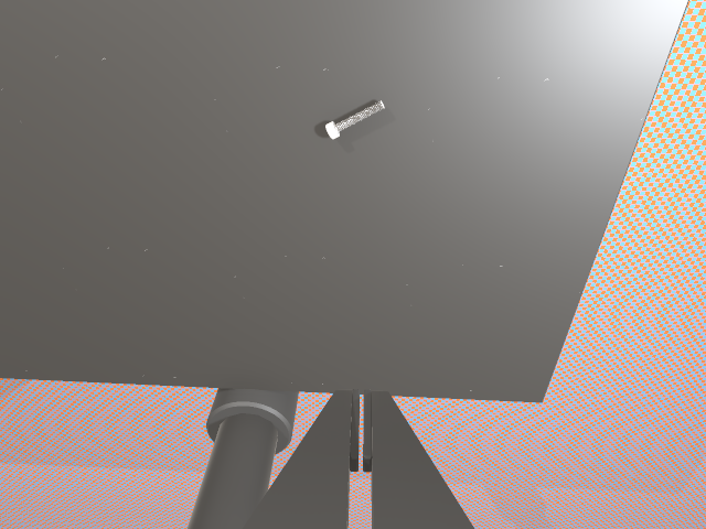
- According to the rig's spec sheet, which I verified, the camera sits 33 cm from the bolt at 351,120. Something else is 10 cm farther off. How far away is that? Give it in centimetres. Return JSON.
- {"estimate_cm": 43}
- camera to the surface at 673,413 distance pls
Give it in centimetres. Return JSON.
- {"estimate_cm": 153.2}
